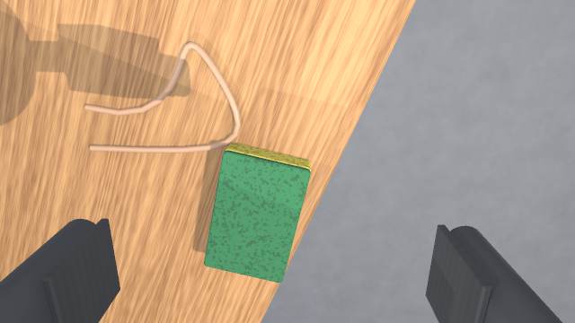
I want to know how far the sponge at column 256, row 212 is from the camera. about 31.4 centimetres
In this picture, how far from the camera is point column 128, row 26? about 30 centimetres
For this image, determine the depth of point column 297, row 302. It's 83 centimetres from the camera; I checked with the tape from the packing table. 83 centimetres
